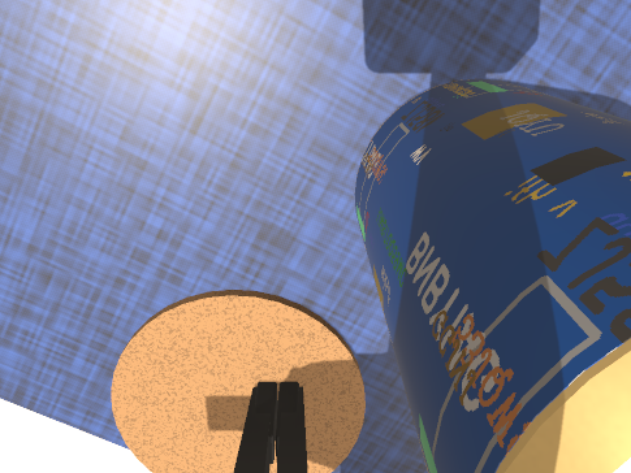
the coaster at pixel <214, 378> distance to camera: 18.3 cm.
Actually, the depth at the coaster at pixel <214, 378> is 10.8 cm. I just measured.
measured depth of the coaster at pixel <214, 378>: 10.8 cm.
